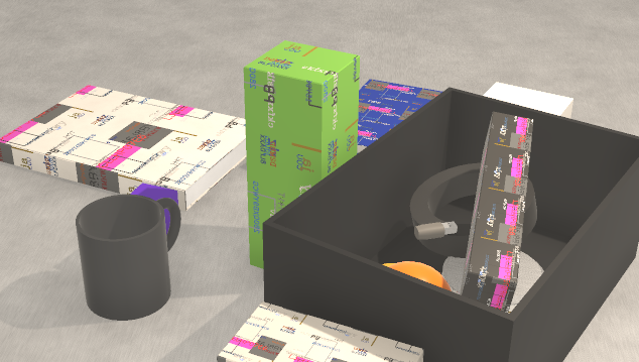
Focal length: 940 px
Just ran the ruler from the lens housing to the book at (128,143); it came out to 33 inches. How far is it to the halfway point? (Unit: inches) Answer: 16.5 inches
